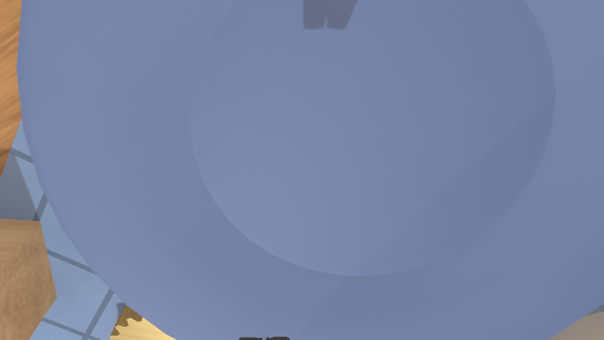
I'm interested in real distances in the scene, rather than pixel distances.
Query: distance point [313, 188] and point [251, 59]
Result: 5.8 cm
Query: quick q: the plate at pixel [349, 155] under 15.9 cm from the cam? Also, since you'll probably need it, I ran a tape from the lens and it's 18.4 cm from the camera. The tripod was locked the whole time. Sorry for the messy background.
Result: no
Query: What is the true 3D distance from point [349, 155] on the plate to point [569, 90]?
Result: 8.4 cm
